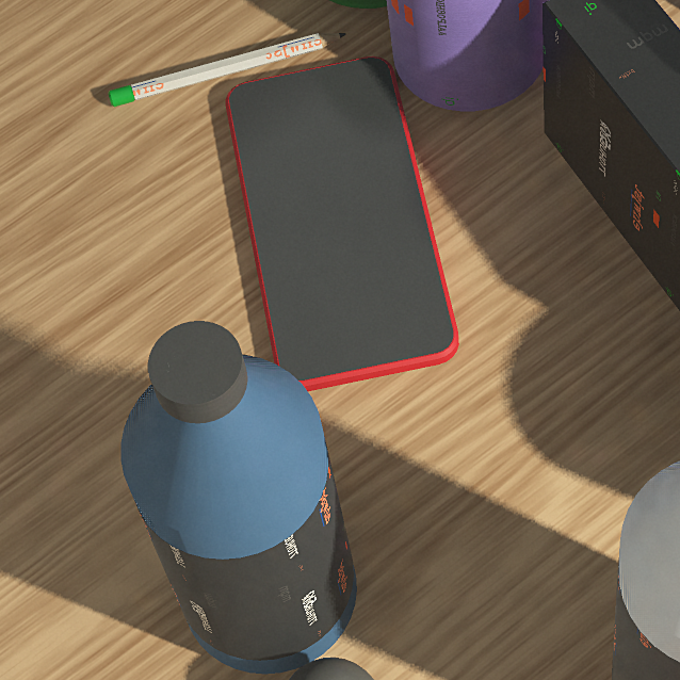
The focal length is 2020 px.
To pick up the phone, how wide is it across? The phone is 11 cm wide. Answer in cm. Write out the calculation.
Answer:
Physical span: about 11.0 cm, as given
So the width is 11.0 cm.
